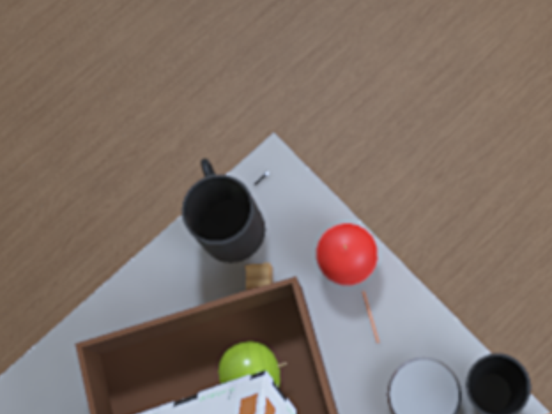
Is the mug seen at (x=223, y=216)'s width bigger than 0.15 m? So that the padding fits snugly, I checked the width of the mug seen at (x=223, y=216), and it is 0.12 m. No.
